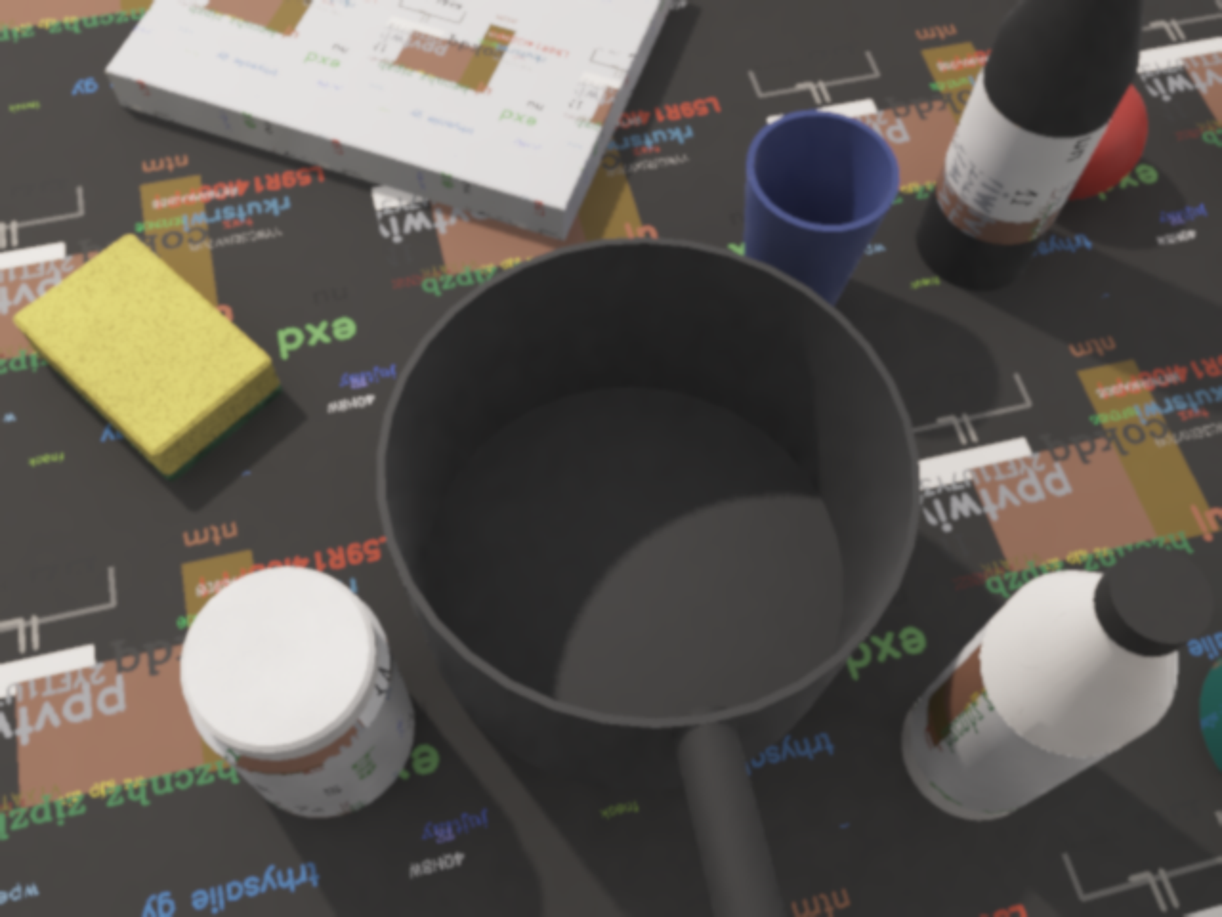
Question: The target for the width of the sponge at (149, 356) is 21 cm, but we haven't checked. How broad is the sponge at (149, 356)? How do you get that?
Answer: Depth ~ 56.6 cm
Opposite edges: (96, 408), (202, 298)
Size in the image = sqrt((202 - 96)**2 + (408 - 298)**2) = 153 px
Focal length ~ 1240 px
Physical size = depth * size in the image / focal length = 56.6 * 153 / 1240 = 7.0 cm
